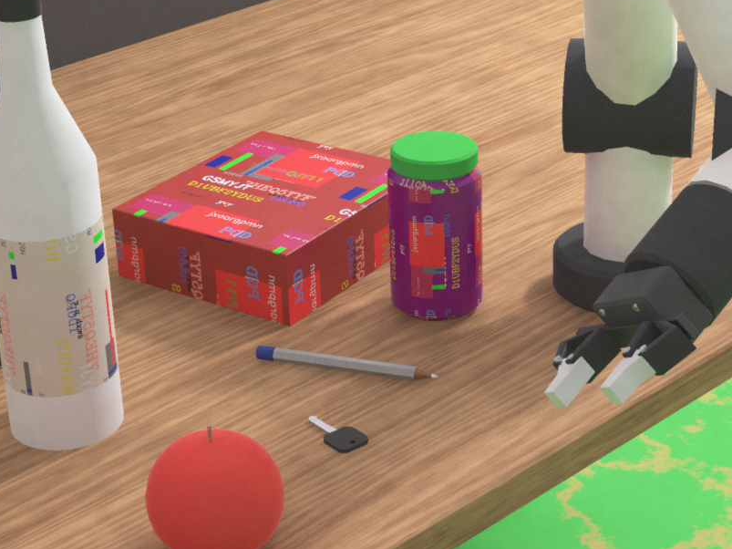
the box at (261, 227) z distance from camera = 1331 mm
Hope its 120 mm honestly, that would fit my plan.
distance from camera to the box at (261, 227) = 1331 mm
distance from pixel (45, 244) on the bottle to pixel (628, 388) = 368 mm
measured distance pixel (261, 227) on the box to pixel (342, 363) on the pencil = 144 mm
